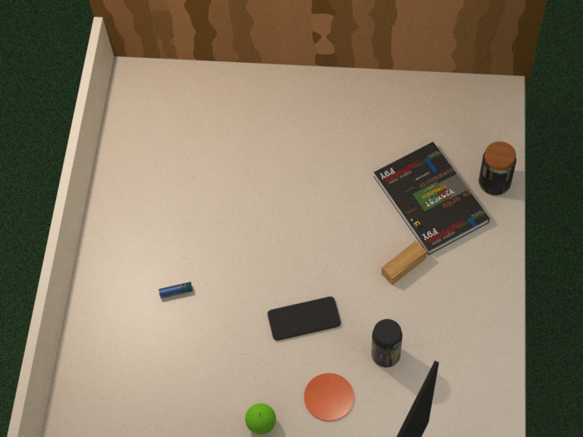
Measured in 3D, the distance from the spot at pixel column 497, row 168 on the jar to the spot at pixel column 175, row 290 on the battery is 2.4 feet.
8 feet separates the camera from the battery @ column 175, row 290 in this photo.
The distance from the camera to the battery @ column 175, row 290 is 8 feet.
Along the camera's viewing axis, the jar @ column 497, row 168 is 8 feet out.
